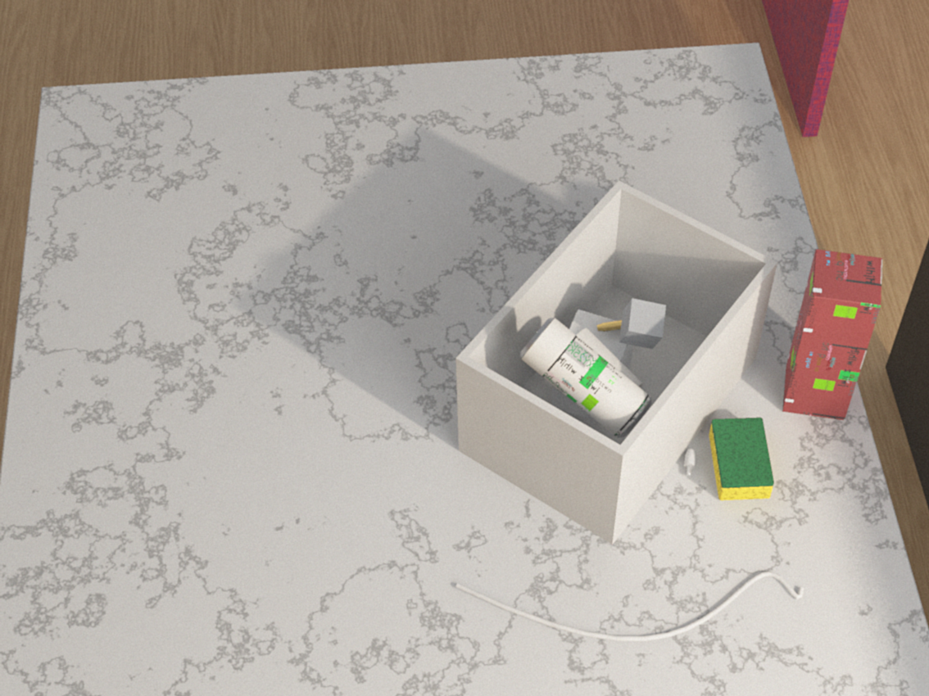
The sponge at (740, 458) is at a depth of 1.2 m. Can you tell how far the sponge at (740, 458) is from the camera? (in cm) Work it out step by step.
Depth = 120.0 cm (from the question)
There's nothing to calculate: the depth is 120.0 cm.
